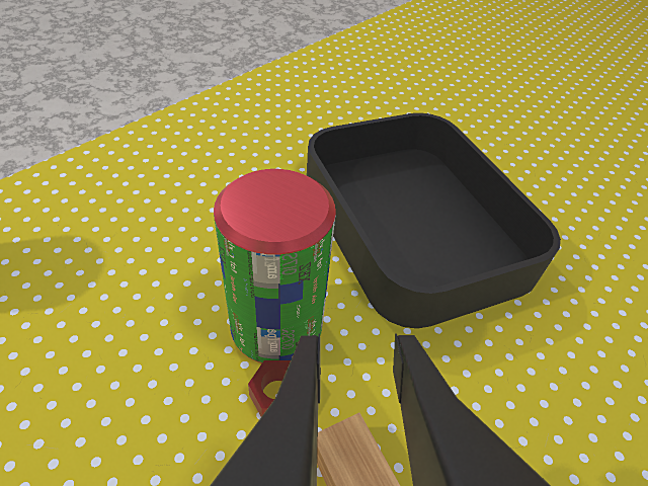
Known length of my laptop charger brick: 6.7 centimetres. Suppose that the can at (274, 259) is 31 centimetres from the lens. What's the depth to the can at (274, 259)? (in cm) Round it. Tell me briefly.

31 centimetres.

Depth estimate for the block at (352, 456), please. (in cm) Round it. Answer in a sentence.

That's 34 centimetres.

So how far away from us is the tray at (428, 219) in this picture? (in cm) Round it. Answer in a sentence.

That's 56 centimetres.

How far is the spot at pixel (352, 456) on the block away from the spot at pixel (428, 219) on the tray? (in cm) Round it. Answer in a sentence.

I get 30 centimetres.

